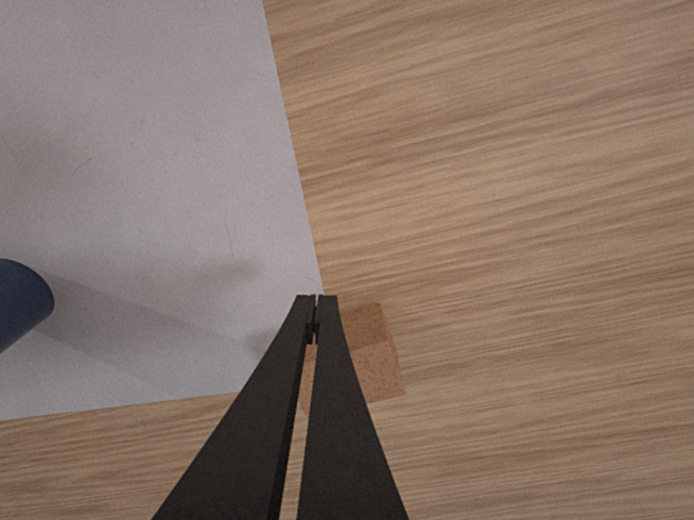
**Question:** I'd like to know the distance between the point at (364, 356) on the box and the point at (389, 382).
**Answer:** Roughly 0.023 metres.

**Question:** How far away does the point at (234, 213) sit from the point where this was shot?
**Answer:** Depth: 0.169 metres.

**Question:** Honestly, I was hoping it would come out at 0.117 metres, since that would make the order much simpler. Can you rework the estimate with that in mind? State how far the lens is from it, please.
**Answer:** The depth is 0.169 metres.

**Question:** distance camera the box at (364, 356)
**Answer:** The depth is 0.16 metres.

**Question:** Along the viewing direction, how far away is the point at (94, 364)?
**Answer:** I'd estimate 0.212 metres.

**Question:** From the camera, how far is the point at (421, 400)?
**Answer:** That's 0.227 metres.

